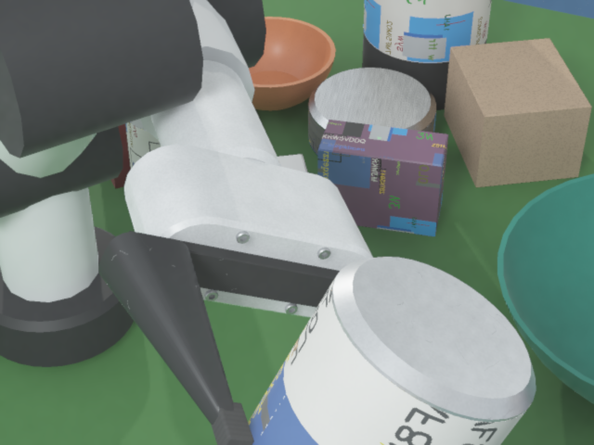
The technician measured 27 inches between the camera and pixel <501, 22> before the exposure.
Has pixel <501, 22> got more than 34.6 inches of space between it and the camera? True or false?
false
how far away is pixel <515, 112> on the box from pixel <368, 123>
2.8 inches
